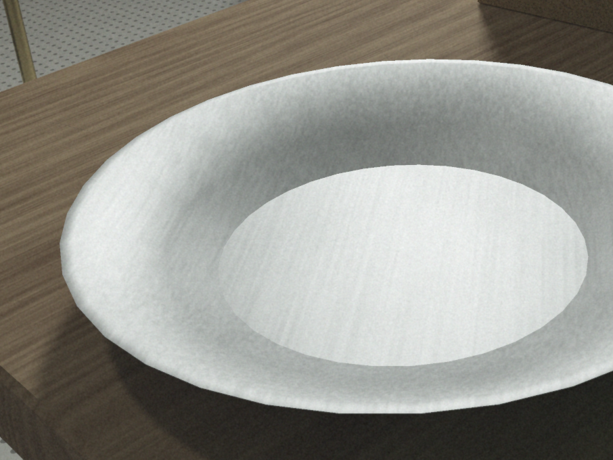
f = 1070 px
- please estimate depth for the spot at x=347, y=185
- It's about 30.8 cm away.
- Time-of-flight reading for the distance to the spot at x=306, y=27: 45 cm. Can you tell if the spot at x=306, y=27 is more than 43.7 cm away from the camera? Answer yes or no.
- yes
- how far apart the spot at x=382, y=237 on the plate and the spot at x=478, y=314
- Straight line: 4.4 cm.
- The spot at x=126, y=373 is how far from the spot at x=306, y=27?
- I get 22.9 cm.
